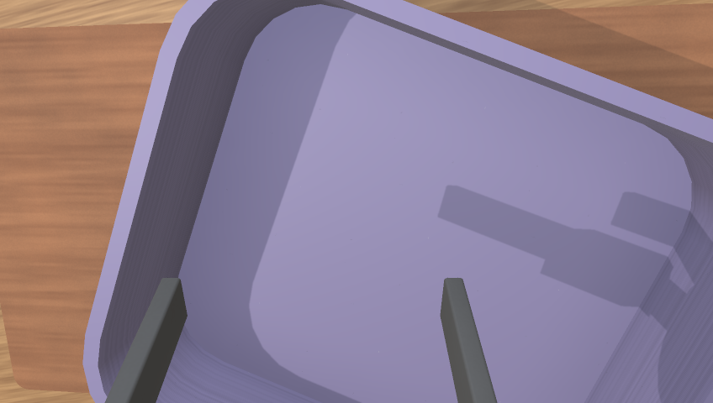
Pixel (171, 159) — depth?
227 millimetres.
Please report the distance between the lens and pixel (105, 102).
283 millimetres.
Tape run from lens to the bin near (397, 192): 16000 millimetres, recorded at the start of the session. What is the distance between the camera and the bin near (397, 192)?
It looks closer to 270 millimetres, so I'd double-check that 16000 millimetres.
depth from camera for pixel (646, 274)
263 millimetres.
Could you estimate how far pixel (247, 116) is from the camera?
271 millimetres.
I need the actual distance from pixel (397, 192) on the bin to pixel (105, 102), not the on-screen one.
154 millimetres.
